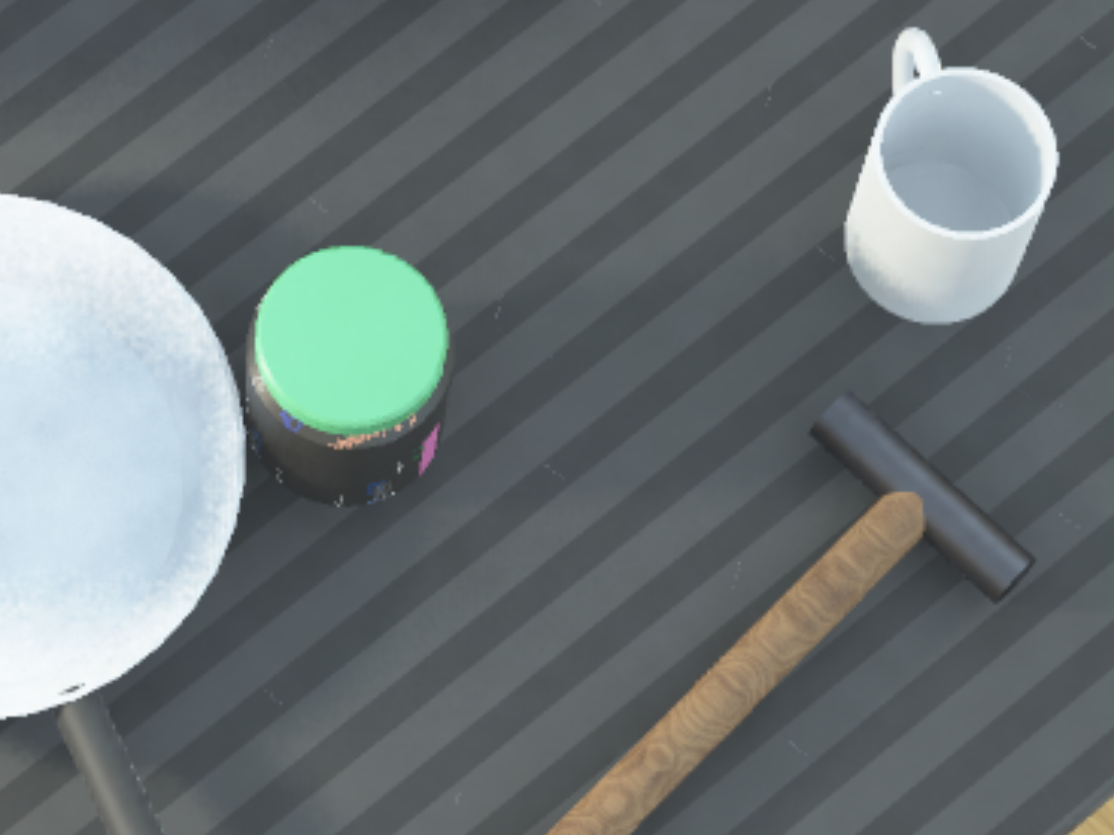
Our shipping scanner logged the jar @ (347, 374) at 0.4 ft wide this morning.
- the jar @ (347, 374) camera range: 10.5 ft
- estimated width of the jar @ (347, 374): 0.4 ft
